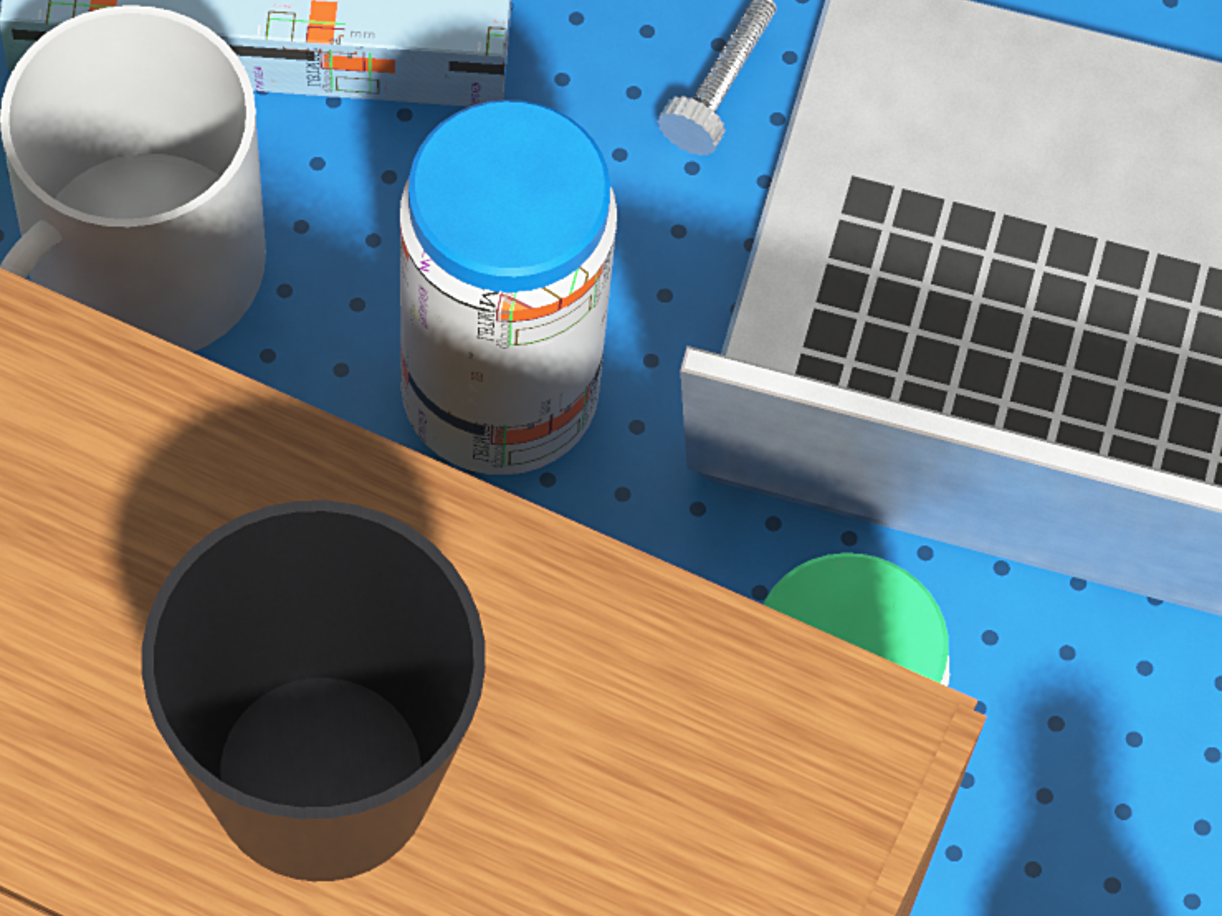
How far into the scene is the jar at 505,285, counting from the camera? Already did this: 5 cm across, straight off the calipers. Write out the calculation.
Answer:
Physical size = 5.0 cm (given)
Endpoints: (400, 286), (609, 286)
Size in pixels = 609 - 400 = 209 px
Focal length ≈ 3730 px
Depth = focal length * physical size / size in pixels = 3730 * 5.0 / 209 = 89.2 cm
